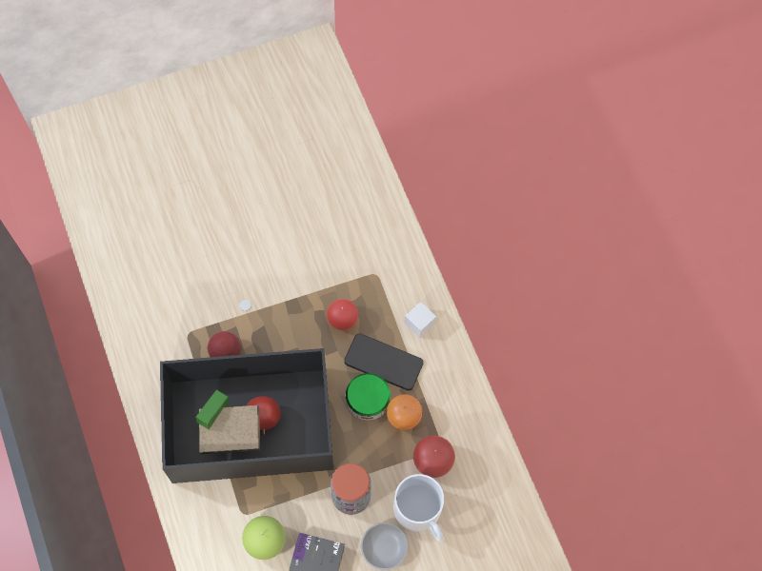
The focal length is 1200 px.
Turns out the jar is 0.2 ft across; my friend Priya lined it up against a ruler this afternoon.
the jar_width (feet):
0.2
